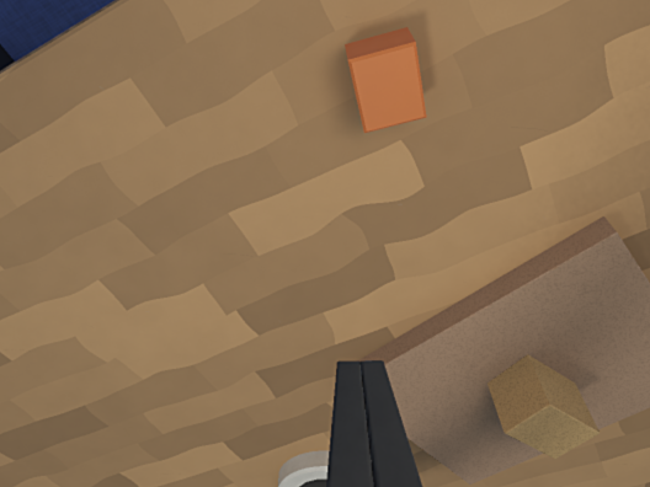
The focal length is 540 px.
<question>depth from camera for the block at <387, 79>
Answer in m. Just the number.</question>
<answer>0.287</answer>
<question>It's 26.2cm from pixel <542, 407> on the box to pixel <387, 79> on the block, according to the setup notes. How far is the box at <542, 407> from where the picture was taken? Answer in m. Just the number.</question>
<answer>0.391</answer>
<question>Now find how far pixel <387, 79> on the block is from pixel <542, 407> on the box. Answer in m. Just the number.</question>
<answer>0.262</answer>
